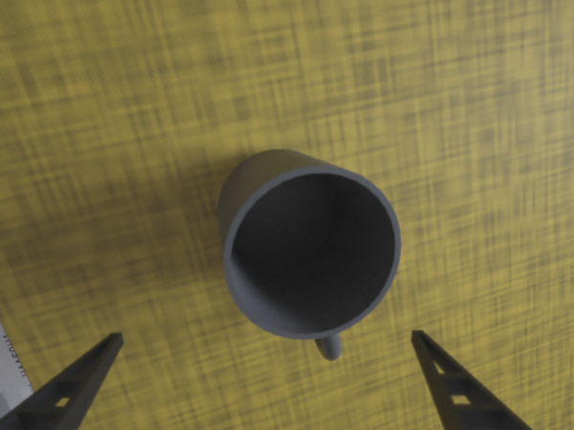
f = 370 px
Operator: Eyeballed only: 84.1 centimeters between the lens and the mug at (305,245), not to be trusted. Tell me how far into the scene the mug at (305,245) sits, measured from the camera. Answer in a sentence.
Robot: The z-distance from the camera to the mug at (305,245) is 24.8 centimeters.
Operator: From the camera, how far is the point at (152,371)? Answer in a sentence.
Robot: The point at (152,371) sits 25.2 centimeters from the camera.
